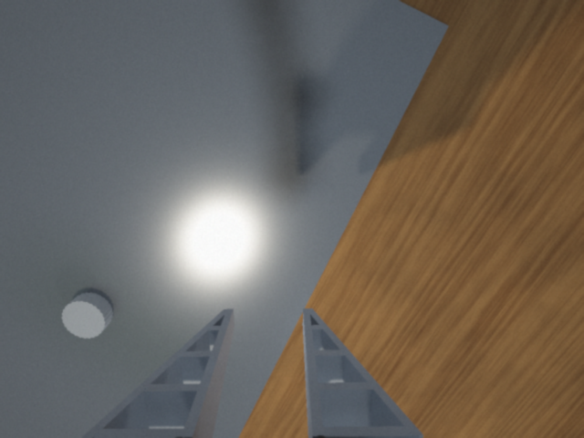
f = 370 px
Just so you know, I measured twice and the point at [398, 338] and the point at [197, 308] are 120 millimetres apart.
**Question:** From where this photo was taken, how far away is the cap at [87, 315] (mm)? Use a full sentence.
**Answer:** The cap at [87, 315] sits 208 millimetres from the camera.

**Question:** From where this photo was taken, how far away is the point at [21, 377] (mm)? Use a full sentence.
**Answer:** The point at [21, 377] has a depth from the camera of 233 millimetres.

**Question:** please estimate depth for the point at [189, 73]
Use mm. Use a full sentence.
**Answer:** In camera coordinates, the point at [189, 73] has a depth of 177 millimetres.

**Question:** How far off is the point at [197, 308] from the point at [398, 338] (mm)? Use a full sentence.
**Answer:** The segment joining the point at [398, 338] and the point at [197, 308] has a length of 120 millimetres.

